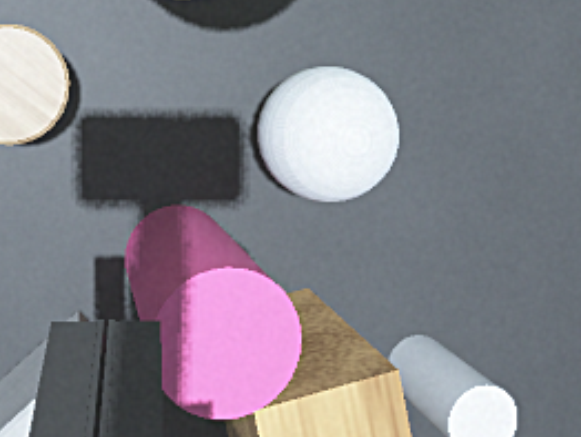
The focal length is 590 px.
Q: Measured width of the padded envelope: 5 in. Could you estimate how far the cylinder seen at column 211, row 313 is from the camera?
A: Approximately 5.7 in
